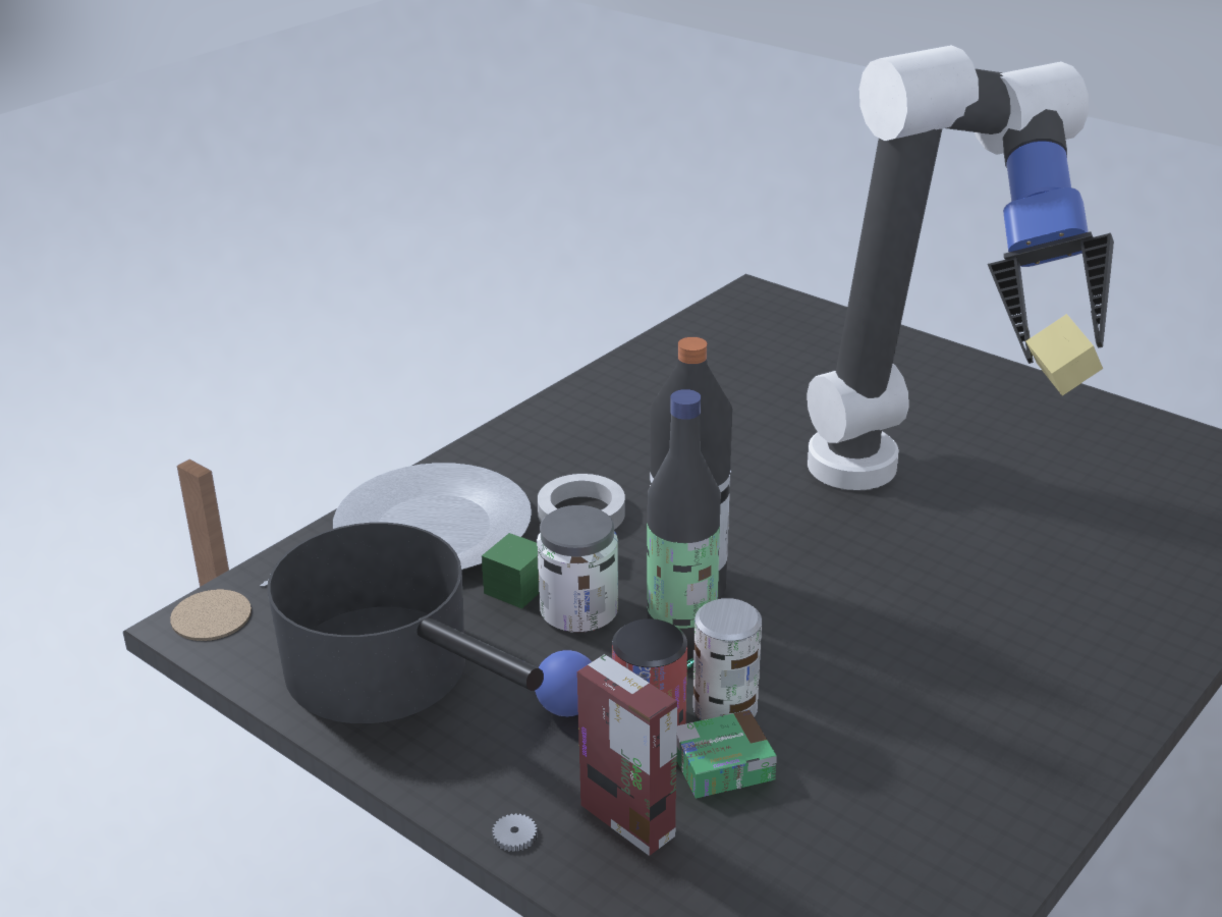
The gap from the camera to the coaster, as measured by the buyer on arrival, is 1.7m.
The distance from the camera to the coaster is 1.7m.
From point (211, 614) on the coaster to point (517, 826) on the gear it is 0.5m.
